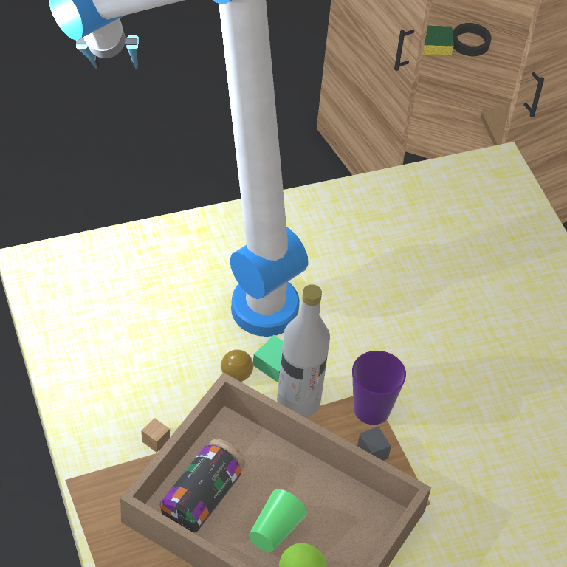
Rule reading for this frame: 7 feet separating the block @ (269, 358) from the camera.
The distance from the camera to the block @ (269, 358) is 7 feet.
